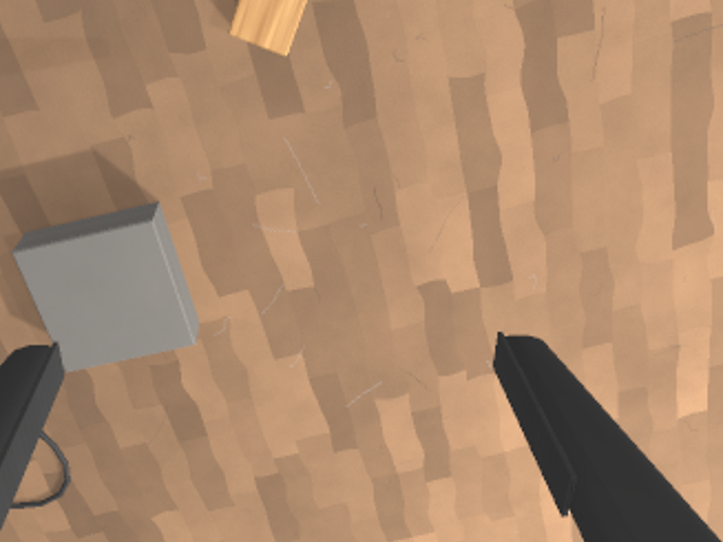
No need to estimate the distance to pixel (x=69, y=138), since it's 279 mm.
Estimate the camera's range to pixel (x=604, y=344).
349 mm.
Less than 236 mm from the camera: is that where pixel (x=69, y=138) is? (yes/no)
No.
